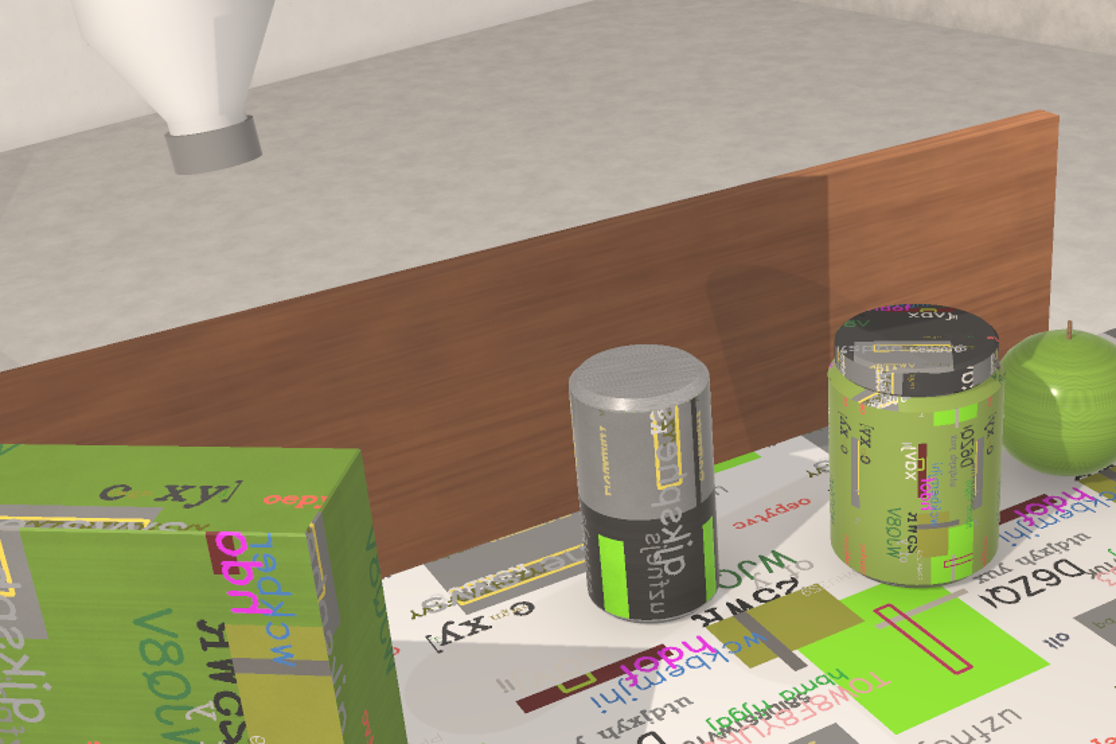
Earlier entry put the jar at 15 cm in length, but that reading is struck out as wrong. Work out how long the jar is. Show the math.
Depth ≈ 77.4 cm
Edge pixels: (916, 304), (916, 587)
Size in pixels = 587 - 304 = 283 px
Focal length ≈ 1580 px
Real size = depth · size in pixels / focal length = 77.4 · 283 / 1580 = 13.9 cm
